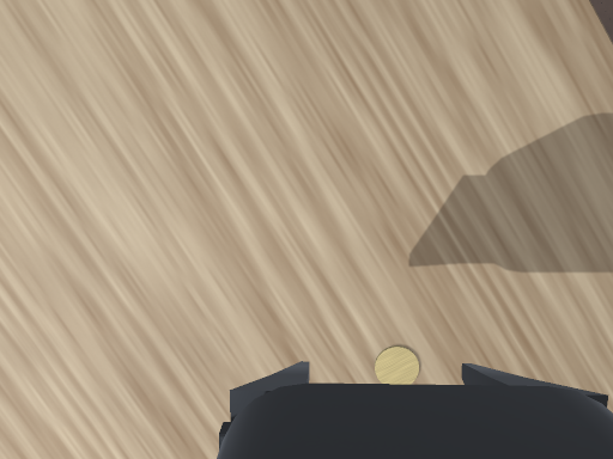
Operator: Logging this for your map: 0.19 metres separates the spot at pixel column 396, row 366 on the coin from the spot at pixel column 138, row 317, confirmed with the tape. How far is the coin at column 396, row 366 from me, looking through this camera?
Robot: It's 0.32 metres away.
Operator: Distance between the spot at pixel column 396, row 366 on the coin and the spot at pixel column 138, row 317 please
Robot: 0.19 metres, going by the figure you gave.
